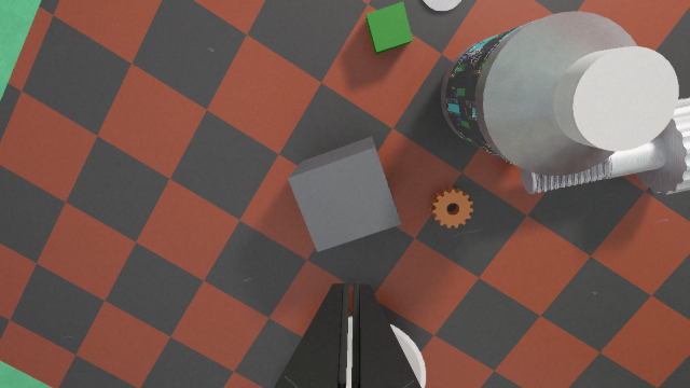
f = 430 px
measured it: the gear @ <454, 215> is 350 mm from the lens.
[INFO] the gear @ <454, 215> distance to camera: 350 mm.
